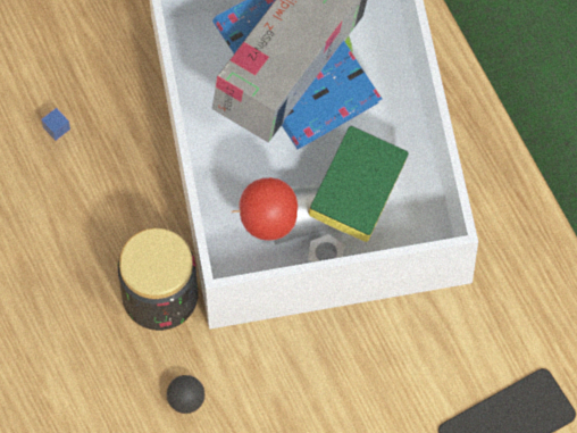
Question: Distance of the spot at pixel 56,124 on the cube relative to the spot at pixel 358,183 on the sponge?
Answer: About 0.36 m.

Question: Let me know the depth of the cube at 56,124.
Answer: About 3.22 m.

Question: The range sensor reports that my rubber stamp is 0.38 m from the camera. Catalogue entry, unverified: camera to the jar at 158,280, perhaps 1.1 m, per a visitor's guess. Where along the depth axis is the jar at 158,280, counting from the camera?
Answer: About 3.05 m.

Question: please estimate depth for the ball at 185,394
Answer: About 3.07 m.

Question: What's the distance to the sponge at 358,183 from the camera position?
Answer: About 3.12 m.

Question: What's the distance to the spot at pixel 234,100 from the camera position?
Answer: About 3.09 m.

